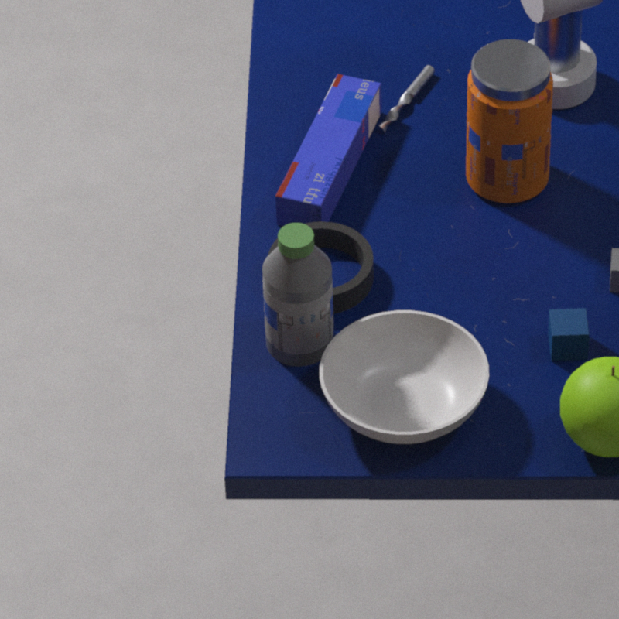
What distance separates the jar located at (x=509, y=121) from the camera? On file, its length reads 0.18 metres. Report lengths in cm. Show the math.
Physical size ≈ 18.0 cm (as stated)
Edge pixels: (508, 202), (511, 40)
Size in pixels = √((511 − 508)² + (202 − 40)²) = 162 px
Focal length ≈ 2990 px
Depth = focal length × physical size / size in pixels = 2990 × 18.0 / 162 = 332.2 cm
